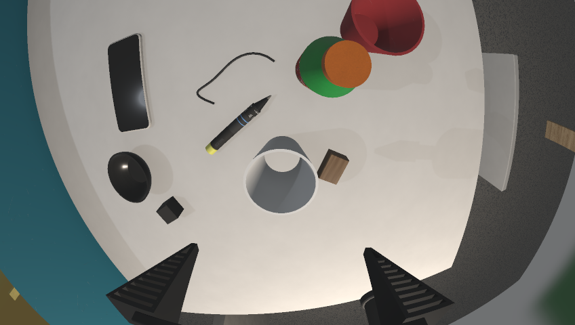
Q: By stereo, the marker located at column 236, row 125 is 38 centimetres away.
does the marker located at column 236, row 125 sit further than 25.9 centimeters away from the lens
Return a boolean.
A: true
